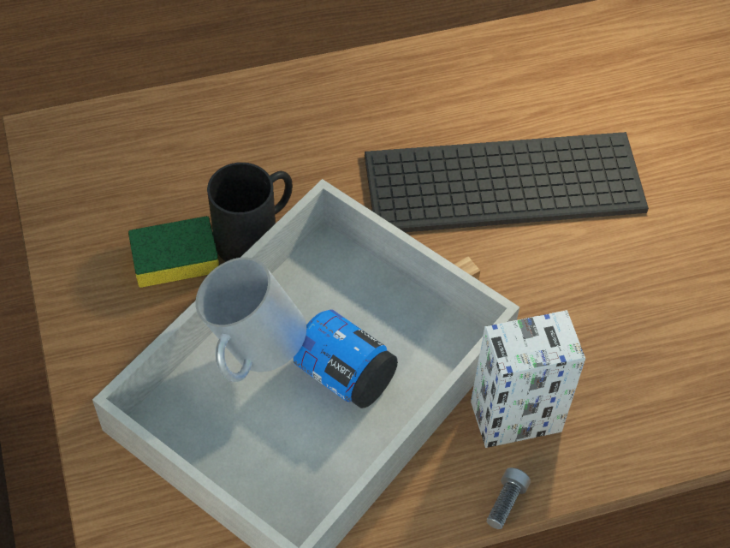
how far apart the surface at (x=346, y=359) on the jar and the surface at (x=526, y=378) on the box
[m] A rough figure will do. 0.2 meters
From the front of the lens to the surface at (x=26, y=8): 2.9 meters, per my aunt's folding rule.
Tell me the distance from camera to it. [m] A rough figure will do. 2.9 meters
